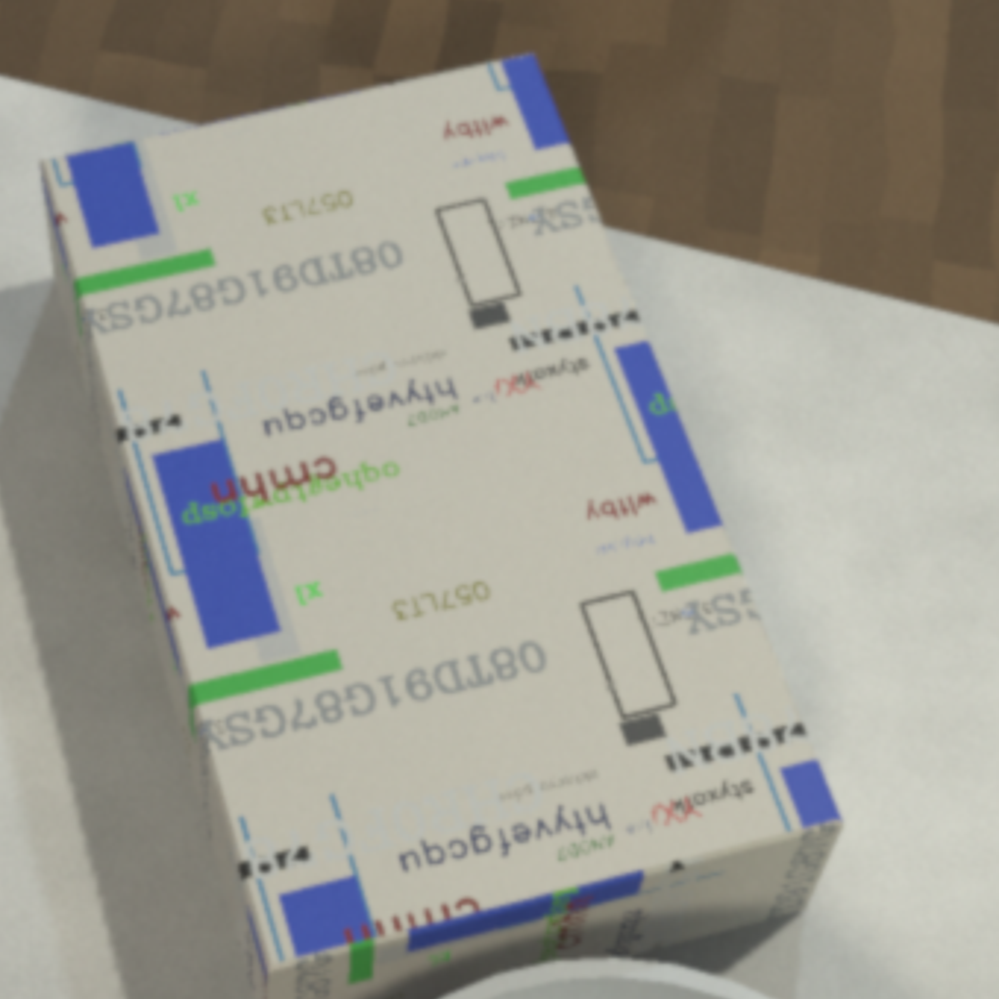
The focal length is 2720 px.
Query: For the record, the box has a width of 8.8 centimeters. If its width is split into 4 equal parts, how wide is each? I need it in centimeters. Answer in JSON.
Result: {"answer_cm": 2.2}
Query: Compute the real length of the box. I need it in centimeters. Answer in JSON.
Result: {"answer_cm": 14.9}
